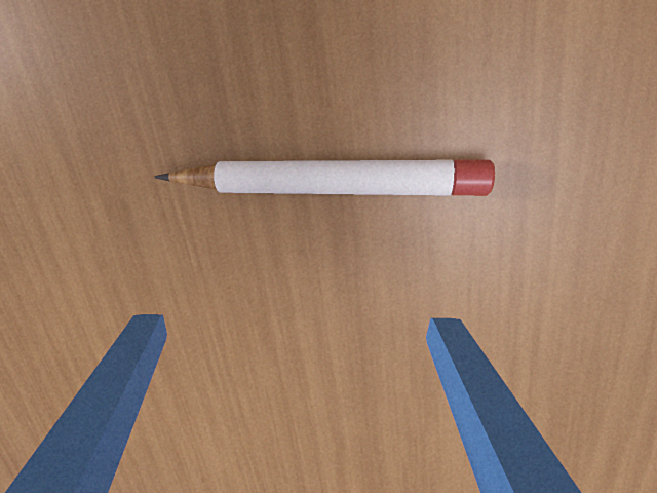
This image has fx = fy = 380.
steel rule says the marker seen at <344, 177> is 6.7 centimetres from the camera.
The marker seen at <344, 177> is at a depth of 6.7 centimetres.
